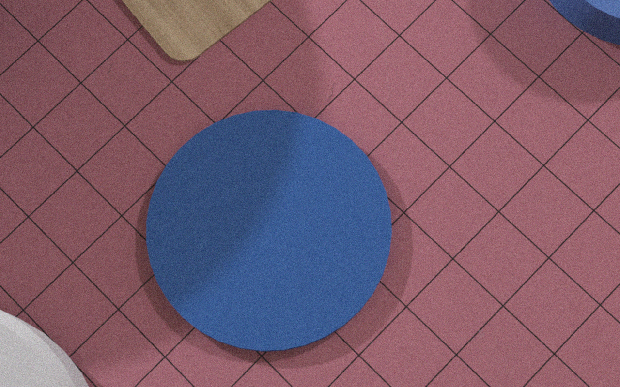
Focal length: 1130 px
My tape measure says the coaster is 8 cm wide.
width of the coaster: 8 cm
